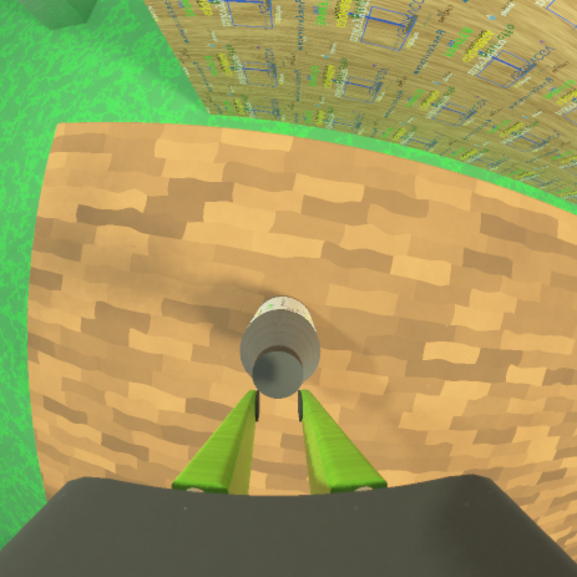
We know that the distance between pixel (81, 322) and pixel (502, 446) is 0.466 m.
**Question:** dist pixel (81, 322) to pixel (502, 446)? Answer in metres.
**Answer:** 0.466 m

